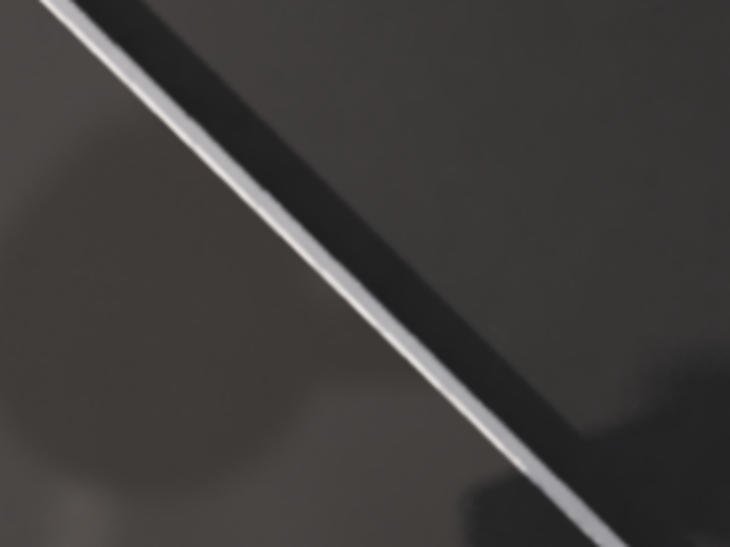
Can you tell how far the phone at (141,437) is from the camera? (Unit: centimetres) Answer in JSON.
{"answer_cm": 17.3}
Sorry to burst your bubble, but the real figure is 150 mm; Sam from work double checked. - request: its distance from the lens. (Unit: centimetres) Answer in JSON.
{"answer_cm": 15}
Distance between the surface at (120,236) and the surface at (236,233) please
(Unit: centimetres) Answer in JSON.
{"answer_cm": 1.2}
